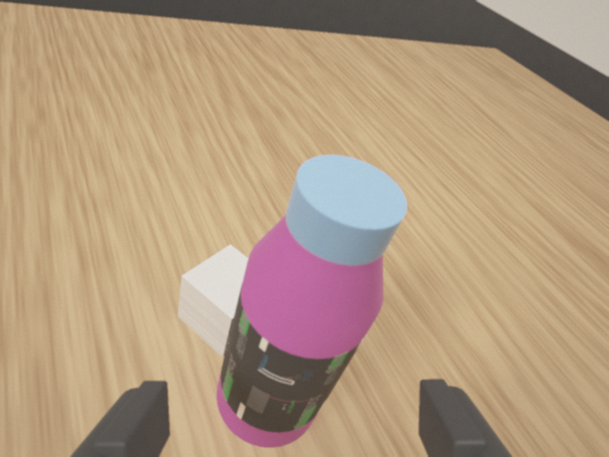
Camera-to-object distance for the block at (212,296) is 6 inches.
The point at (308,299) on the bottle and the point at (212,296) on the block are 2.5 inches apart.
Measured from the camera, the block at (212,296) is 6 inches away.
